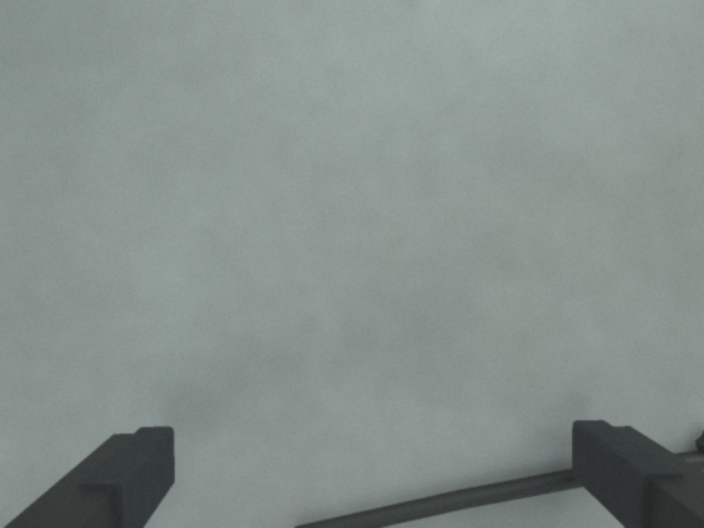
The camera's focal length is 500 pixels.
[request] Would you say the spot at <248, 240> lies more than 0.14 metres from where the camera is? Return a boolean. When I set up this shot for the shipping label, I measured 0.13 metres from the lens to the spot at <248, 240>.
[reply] false
